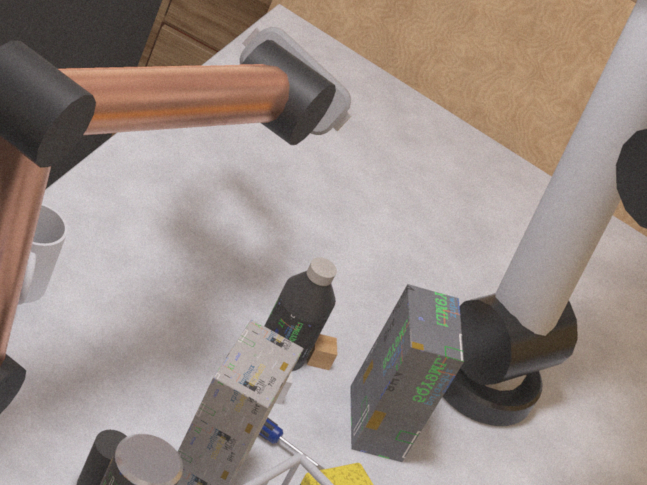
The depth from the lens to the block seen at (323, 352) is 2 metres.
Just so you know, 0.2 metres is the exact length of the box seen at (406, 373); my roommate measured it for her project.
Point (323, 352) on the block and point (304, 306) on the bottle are 0.1 metres apart.
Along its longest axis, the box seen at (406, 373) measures 0.2 metres.
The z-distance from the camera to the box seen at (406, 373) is 1.9 metres.
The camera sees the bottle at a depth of 2 metres.
